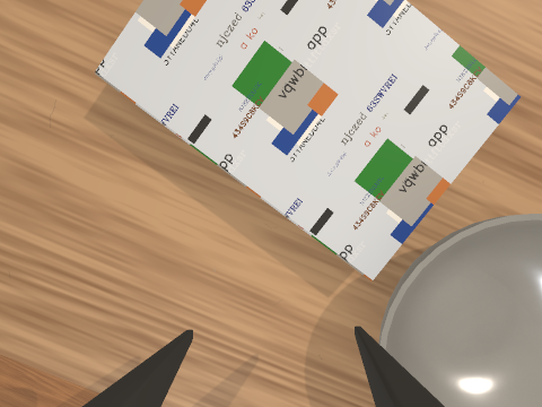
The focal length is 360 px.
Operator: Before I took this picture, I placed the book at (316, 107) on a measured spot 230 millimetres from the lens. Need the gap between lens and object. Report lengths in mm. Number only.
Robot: 230
